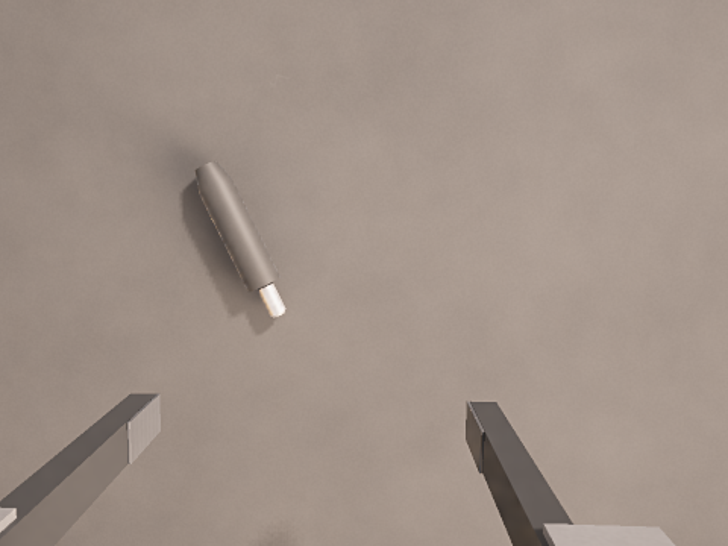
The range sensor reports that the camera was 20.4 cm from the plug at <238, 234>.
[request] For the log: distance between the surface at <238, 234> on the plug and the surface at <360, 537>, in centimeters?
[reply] About 11.4 cm
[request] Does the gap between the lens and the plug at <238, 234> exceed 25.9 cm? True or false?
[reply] False
